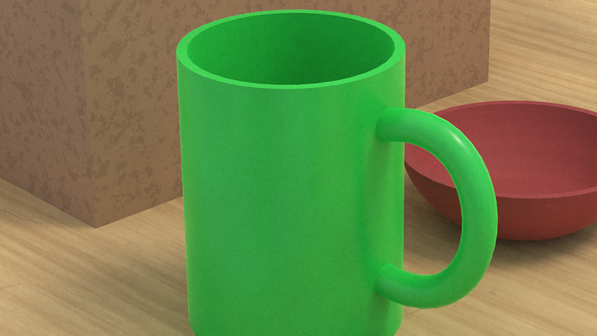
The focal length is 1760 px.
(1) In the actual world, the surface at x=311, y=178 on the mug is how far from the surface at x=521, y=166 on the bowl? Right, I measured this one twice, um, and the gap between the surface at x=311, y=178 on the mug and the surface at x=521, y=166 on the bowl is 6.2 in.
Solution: 6.2 in
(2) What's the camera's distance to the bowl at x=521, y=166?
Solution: 25 in
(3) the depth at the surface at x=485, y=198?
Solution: 19.3 in
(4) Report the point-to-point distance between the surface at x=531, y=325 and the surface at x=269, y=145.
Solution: 4.3 in
